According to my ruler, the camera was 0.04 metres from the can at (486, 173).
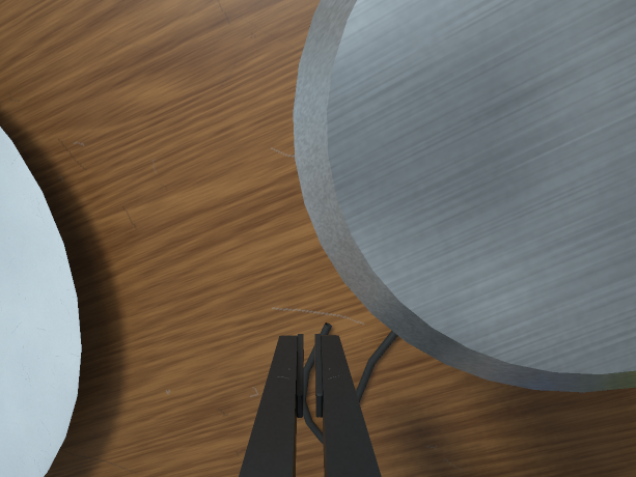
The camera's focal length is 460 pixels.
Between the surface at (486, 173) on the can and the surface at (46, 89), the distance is 0.205 metres.
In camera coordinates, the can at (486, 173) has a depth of 0.04 metres.
